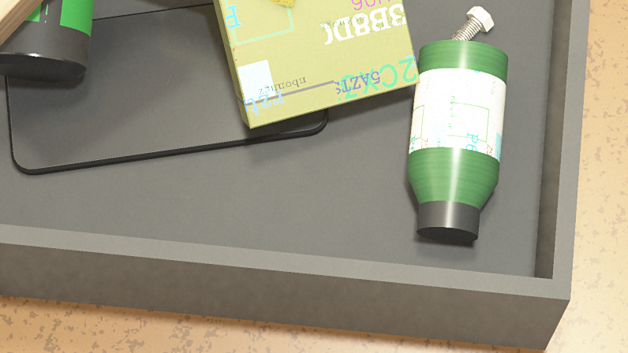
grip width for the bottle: 4.5 centimeters
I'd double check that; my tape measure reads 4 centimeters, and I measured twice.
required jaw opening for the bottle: 4 centimeters
